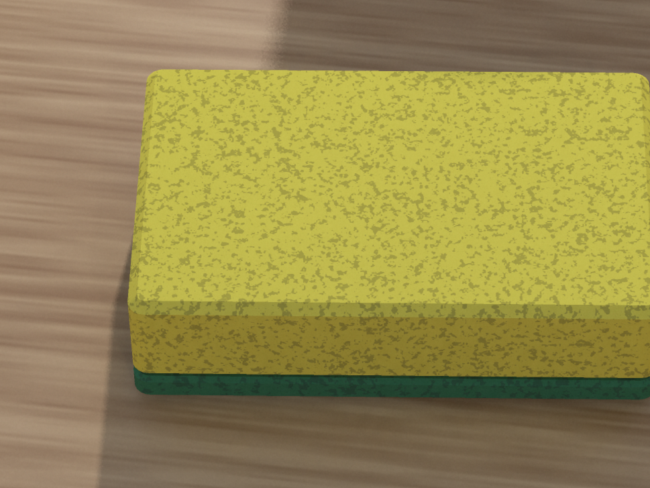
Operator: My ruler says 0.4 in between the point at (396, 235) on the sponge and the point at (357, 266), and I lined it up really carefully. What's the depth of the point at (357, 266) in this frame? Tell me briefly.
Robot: The camera is 22.2 in from the point at (357, 266).
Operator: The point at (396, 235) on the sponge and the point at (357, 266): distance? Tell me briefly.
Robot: I get 0.4 in.
